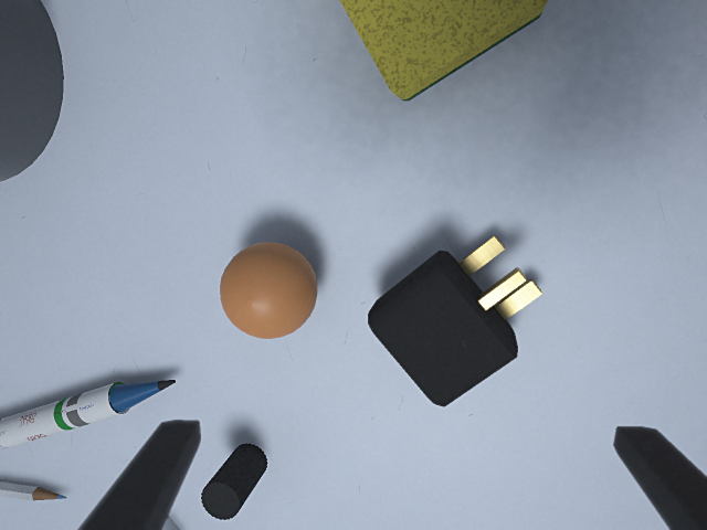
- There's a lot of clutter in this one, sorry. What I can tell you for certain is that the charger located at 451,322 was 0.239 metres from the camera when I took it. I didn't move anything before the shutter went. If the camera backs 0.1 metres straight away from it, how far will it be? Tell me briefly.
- That comes to 0.339 metres.
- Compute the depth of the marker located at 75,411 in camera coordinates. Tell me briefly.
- The depth of the marker located at 75,411 is 0.32 metres.
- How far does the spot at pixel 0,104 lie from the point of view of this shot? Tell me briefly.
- The z-distance from the camera to the spot at pixel 0,104 is 0.265 metres.
